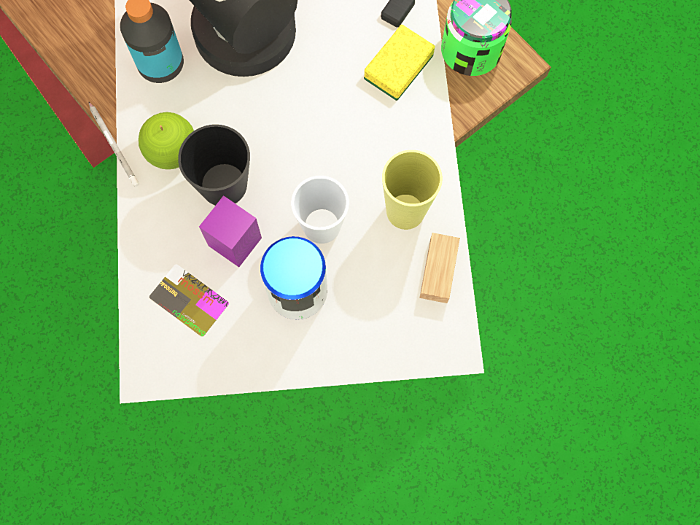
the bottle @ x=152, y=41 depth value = 43.1 inches
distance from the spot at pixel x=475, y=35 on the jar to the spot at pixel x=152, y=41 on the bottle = 15.7 inches
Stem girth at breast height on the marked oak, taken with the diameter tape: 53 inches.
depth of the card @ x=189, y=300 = 43.4 inches
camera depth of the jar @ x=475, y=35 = 43.3 inches
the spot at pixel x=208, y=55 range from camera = 45.8 inches
